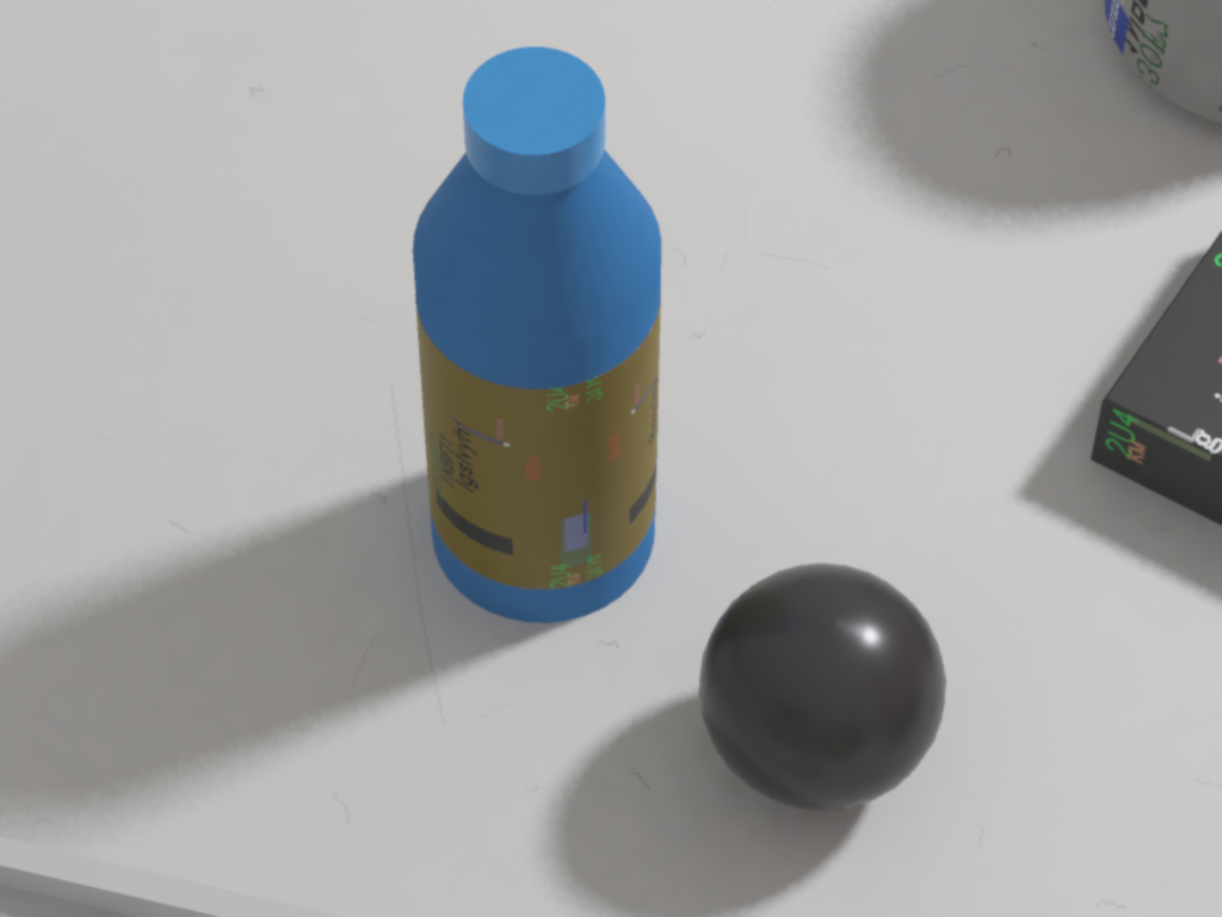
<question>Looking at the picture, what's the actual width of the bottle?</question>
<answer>Approximately 54 millimeters.</answer>
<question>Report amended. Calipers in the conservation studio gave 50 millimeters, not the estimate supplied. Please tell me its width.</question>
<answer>50 millimeters</answer>
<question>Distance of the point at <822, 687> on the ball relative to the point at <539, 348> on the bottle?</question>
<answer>Straight line: 92 millimeters.</answer>
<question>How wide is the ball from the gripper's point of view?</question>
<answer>52 millimeters</answer>
